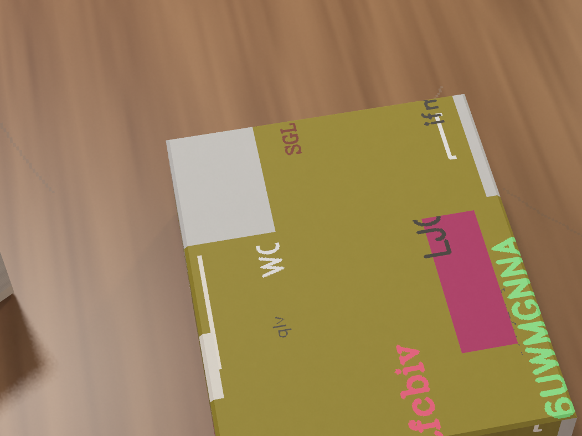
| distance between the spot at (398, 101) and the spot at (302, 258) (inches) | 3.1 |
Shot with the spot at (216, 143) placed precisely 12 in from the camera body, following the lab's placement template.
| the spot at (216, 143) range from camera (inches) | 12 |
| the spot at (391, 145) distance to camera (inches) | 11.9 |
